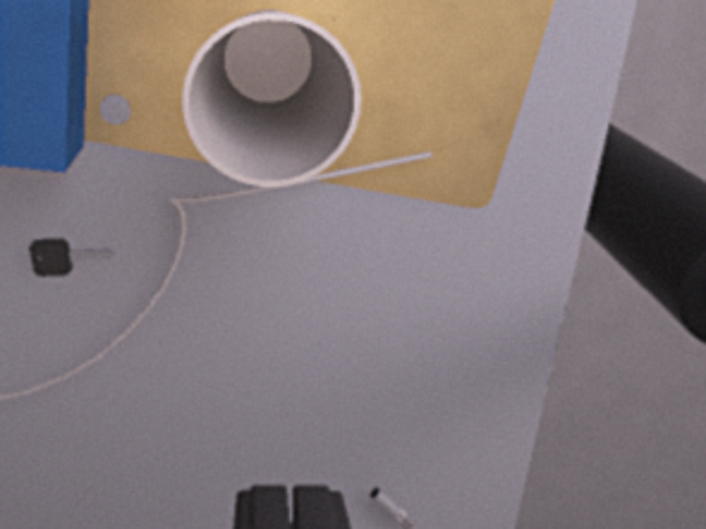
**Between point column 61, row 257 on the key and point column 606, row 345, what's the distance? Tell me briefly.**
It's about 1184 millimeters.

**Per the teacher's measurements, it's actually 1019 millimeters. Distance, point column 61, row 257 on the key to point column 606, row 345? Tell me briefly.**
1019 millimeters, as you mentioned.

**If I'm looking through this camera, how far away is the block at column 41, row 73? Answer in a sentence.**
The camera is 332 millimeters from the block at column 41, row 73.

